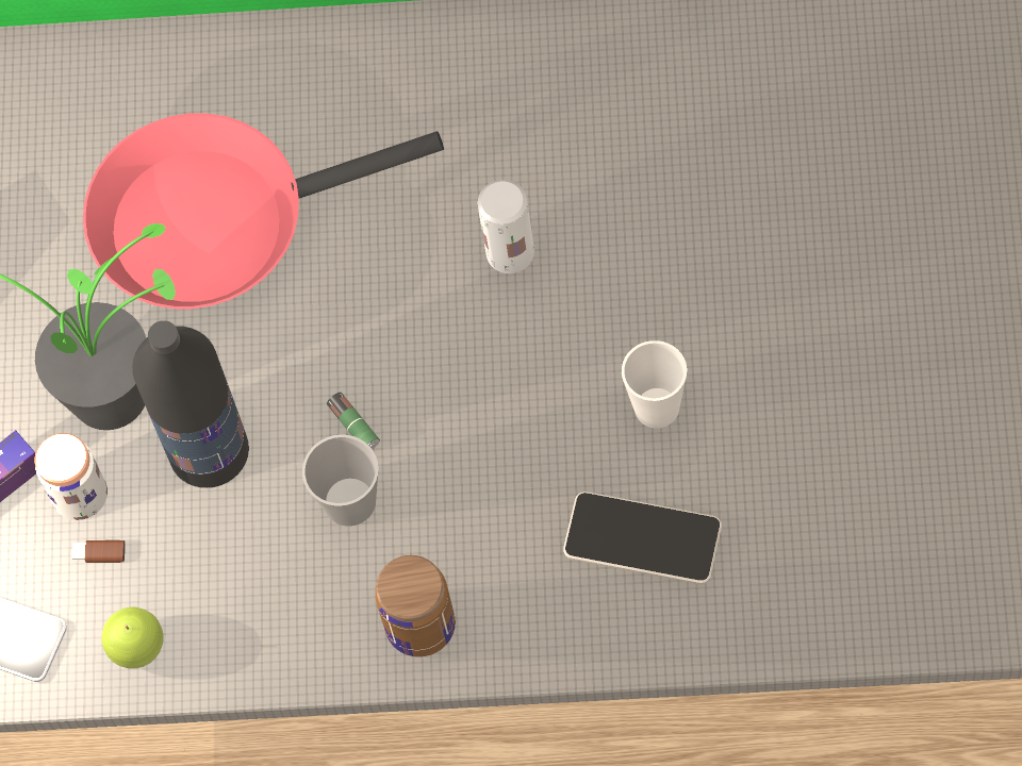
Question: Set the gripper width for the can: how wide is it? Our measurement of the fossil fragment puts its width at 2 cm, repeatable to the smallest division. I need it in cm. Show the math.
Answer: Distance ≈ 368.4 cm
Edge pixels: (483, 230), (529, 222)
Apparent span = sqrt((529 - 483)^2 + (230 - 222)^2) = 47 px
Focal length ≈ 3440 px
Physical span = distance * apparent span / focal length = 368.4 * 47 / 3440 = 5.0 cm
